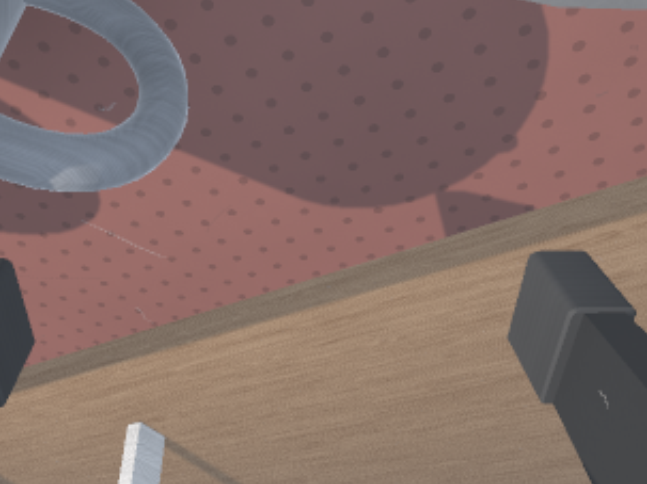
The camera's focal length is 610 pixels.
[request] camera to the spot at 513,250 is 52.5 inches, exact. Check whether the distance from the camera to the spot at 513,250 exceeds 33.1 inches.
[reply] yes
